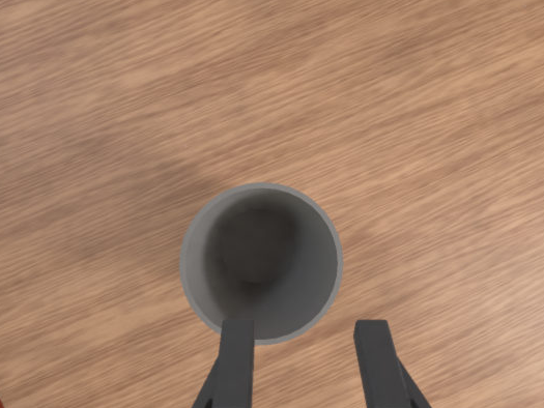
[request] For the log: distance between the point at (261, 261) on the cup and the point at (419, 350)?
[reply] roughly 5.4 in
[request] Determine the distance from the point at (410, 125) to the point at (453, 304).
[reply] roughly 5.4 in
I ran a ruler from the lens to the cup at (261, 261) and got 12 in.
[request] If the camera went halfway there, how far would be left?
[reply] 6 in
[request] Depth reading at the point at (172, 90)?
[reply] roughly 11.9 in
